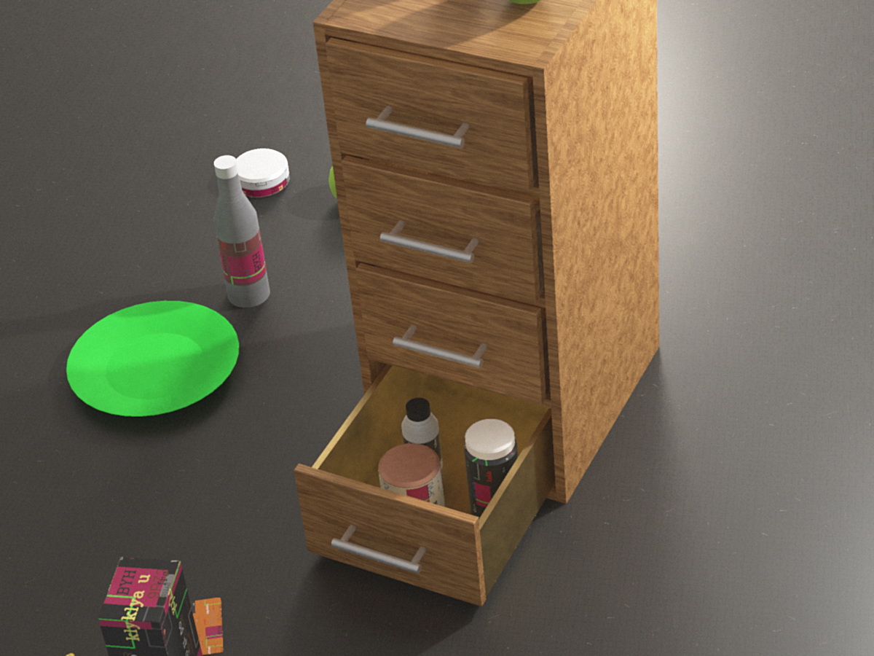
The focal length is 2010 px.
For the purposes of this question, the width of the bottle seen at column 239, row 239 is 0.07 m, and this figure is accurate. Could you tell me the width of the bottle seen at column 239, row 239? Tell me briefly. That's given as 0.07 m.
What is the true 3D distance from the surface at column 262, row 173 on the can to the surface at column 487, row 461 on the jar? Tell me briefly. 0.97 m
